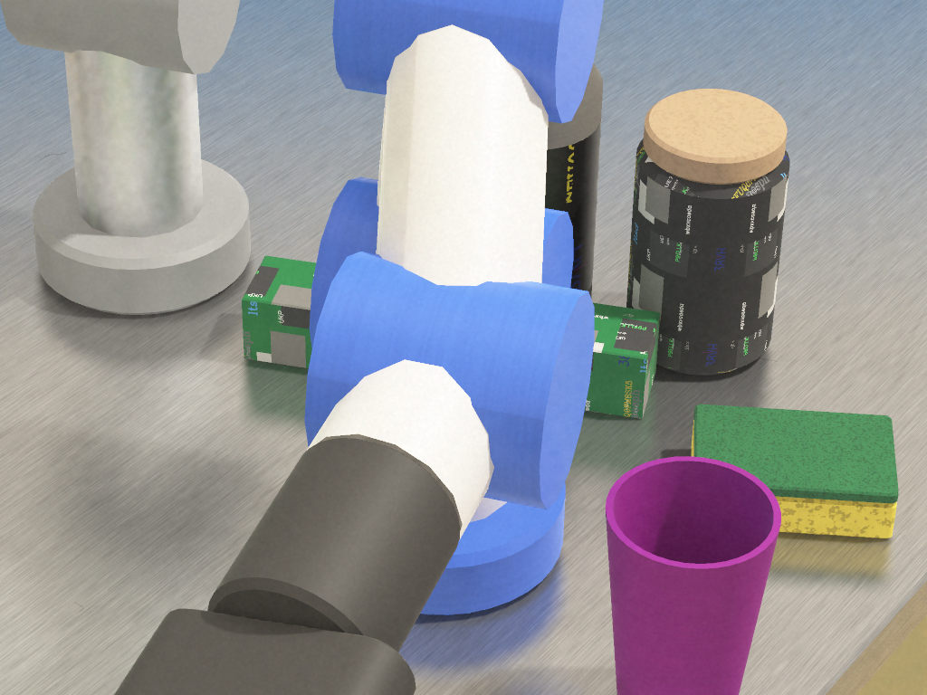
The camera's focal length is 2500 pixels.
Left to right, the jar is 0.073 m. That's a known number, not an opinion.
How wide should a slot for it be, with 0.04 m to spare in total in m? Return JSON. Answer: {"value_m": 0.113}
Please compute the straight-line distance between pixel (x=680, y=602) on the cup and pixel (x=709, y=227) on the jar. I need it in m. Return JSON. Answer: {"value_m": 0.268}
